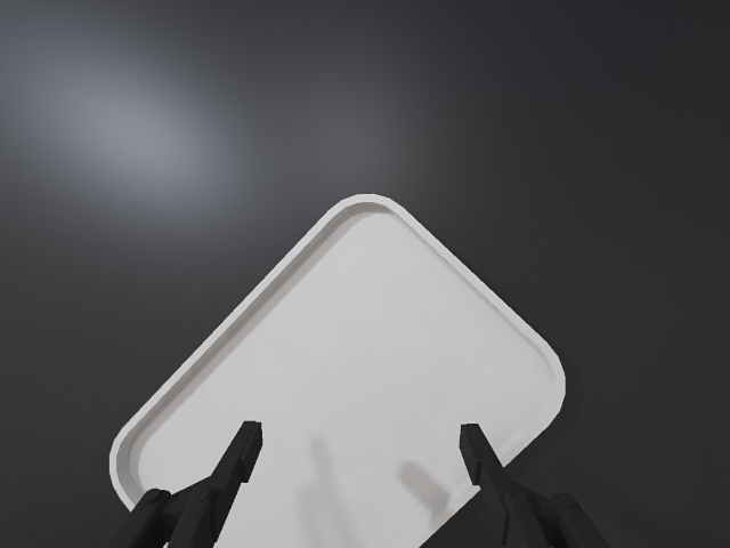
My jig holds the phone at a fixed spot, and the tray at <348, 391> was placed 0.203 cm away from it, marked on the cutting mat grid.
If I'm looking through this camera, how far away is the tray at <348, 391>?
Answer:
That 0.203 cm doesn't fit this picture. I'd estimate 0.203 m.
